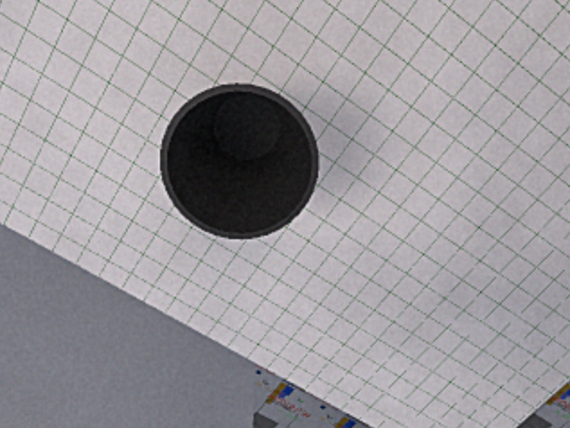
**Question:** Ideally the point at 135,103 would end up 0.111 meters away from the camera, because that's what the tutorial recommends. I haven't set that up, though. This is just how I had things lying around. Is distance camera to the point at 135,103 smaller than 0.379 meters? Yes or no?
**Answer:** yes

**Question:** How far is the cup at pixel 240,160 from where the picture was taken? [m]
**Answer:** The cup at pixel 240,160 has a depth from the camera of 0.287 meters.

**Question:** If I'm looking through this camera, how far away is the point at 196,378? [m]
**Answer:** The camera is separated from the point at 196,378 by 0.841 meters.

